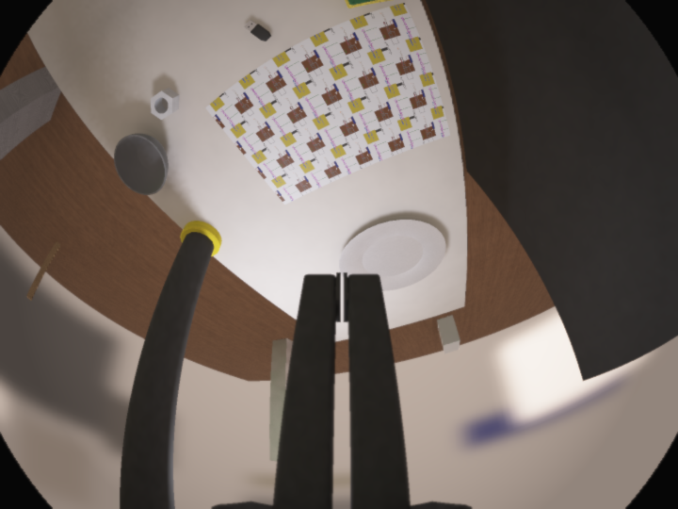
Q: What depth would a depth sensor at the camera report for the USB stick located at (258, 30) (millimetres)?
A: 181 millimetres.
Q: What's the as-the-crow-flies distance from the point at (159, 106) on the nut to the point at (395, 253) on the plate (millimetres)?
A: 516 millimetres.
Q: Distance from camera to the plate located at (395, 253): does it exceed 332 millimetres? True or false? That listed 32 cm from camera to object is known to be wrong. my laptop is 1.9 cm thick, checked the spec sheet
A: True.
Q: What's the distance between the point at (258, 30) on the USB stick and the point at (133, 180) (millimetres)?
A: 309 millimetres.
